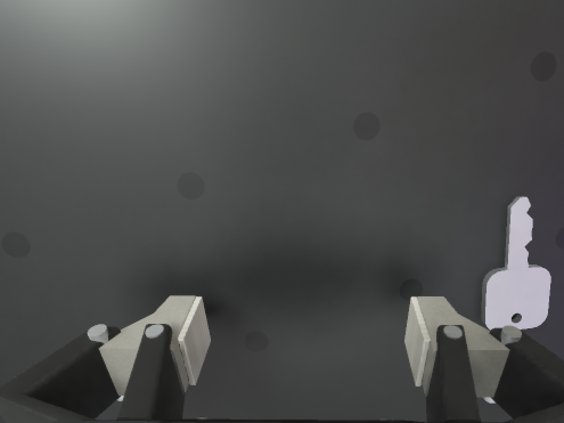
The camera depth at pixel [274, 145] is 123 mm.
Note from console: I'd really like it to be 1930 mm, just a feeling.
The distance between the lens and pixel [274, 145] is 123 mm.
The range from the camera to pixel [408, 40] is 118 mm.
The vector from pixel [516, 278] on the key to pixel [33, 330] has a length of 167 mm.
